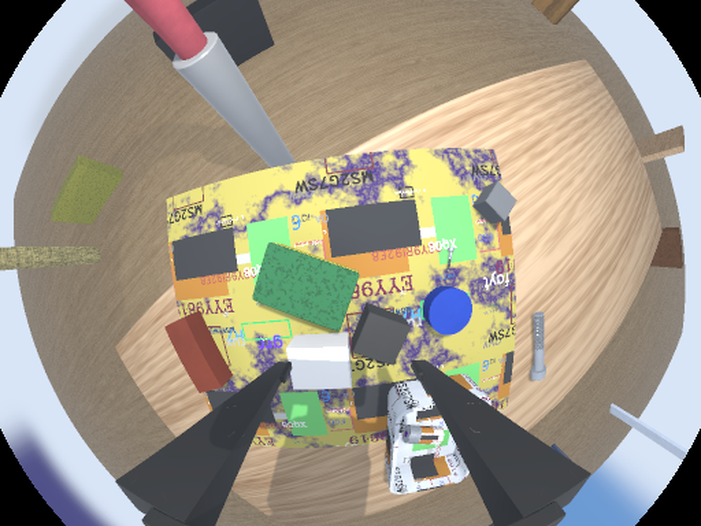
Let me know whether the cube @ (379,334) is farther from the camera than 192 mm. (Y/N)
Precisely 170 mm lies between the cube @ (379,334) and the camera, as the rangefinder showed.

N.

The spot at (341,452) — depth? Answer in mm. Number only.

212

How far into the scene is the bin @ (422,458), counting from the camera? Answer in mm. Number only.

209

